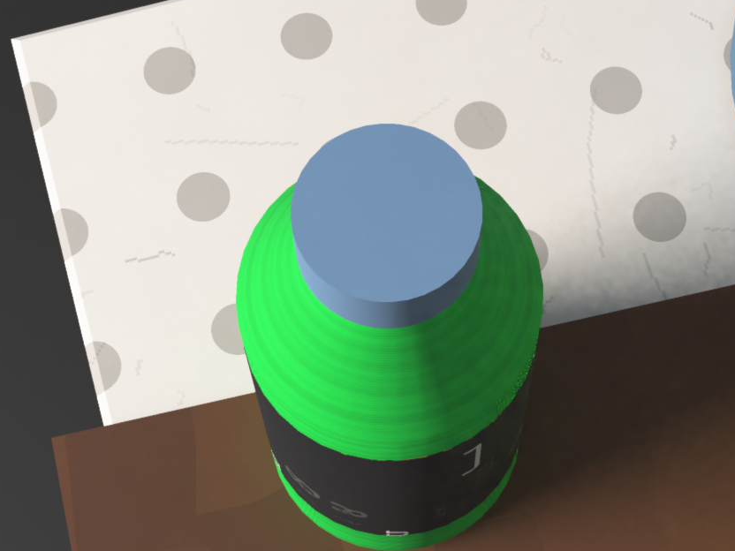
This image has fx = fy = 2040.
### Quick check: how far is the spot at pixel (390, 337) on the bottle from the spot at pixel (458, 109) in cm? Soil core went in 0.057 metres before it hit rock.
14.5 cm

